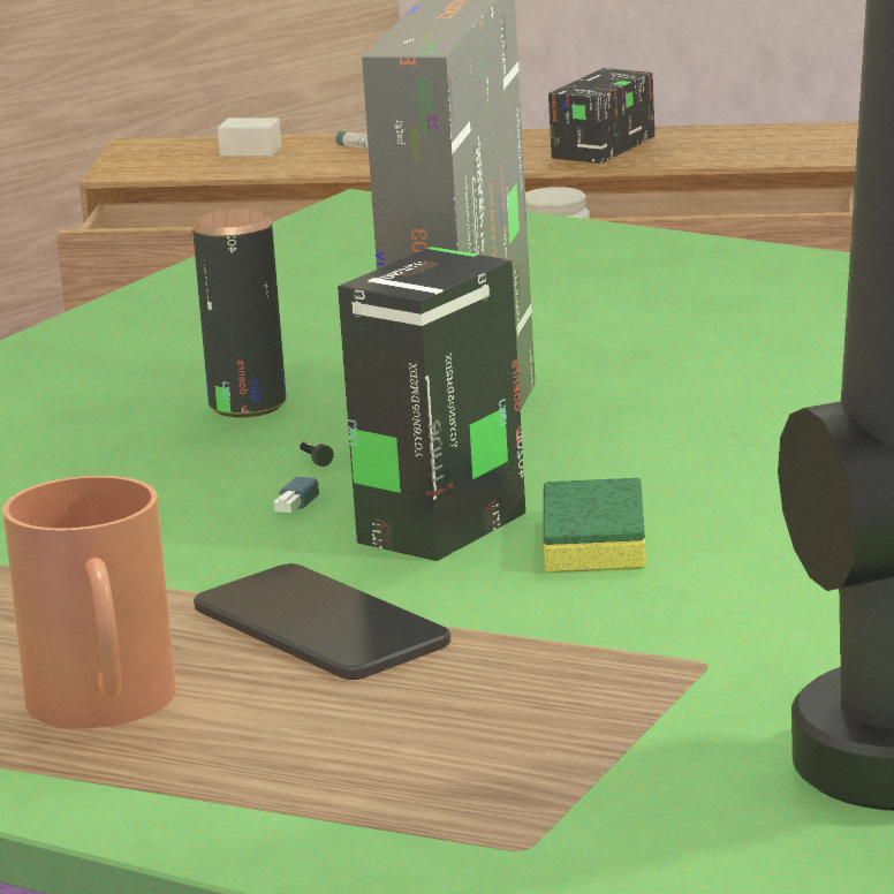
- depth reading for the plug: 2.1 m.
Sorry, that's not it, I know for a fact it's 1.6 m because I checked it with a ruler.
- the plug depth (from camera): 1.6 m.
